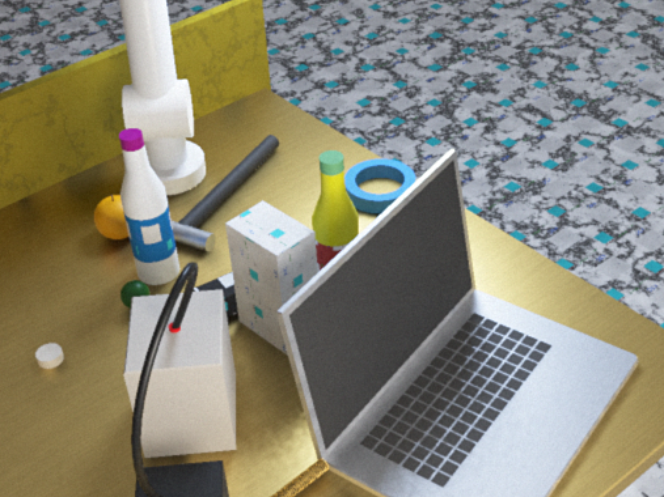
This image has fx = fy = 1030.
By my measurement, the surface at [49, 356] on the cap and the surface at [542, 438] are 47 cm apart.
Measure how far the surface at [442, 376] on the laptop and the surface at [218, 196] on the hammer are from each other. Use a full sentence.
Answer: The 3D distance between the surface at [442, 376] on the laptop and the surface at [218, 196] on the hammer comes to 36.6 cm.
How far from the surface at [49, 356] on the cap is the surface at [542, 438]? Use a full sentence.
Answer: The segment joining the surface at [49, 356] on the cap and the surface at [542, 438] has a length of 47 cm.
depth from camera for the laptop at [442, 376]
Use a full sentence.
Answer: Along the camera's viewing axis, the laptop at [442, 376] is 94.4 cm out.
